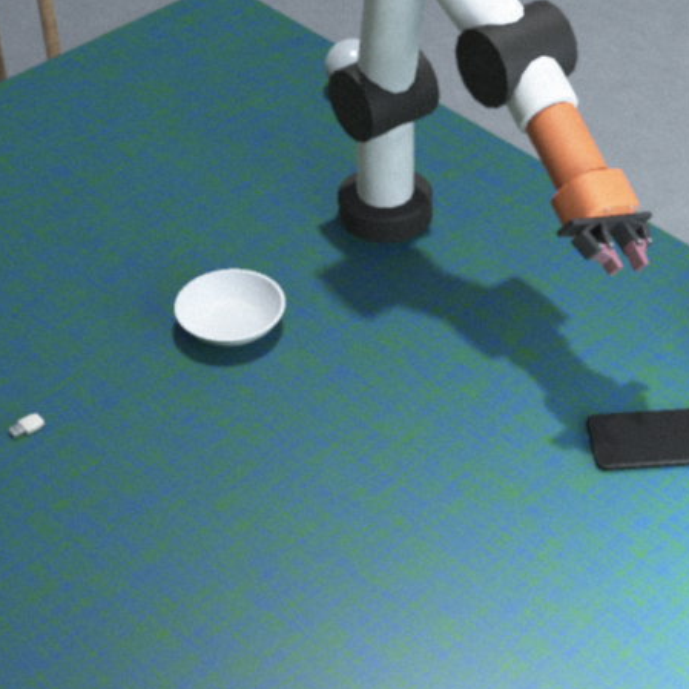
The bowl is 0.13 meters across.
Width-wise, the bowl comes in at 0.13 meters.
